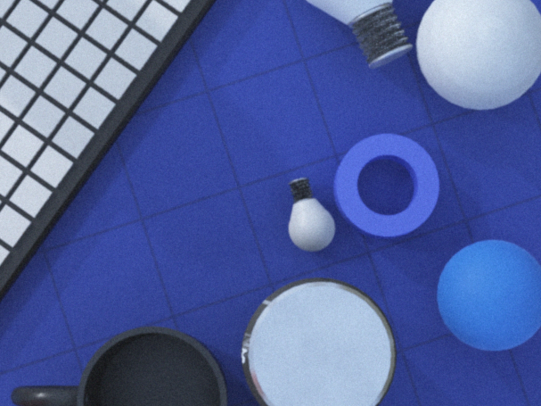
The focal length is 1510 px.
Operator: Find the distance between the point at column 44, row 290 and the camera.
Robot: Around 80.1 cm.
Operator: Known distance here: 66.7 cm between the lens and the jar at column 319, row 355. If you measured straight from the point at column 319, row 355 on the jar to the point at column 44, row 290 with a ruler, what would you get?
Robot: Around 19.6 cm.
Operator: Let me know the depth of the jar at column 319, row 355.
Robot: 66.7 cm.
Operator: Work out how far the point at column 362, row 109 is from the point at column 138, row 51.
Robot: Around 12.4 cm.
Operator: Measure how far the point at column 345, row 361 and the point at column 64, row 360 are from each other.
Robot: Around 19.3 cm.
